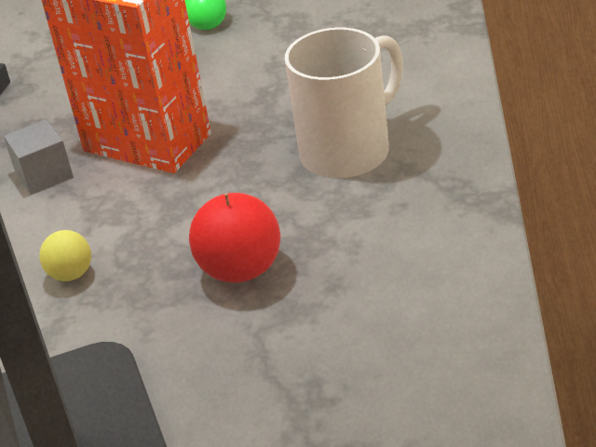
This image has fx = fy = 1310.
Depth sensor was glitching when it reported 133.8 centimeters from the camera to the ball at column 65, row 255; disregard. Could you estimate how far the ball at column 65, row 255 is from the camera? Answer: 100.4 centimeters.
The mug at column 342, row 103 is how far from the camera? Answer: 104.3 centimeters.
